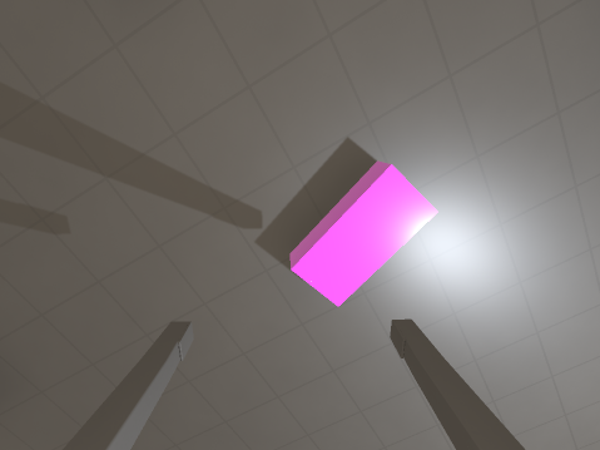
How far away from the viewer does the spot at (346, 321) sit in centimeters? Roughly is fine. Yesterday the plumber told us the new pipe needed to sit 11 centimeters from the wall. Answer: Depth: 22 centimeters.
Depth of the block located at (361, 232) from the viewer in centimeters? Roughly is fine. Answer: Looks like 17 centimeters.
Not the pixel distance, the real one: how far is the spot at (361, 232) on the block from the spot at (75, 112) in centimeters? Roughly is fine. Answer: roughly 19 centimeters
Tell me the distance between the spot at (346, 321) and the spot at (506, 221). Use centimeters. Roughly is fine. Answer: About 14 centimeters, straight-line.
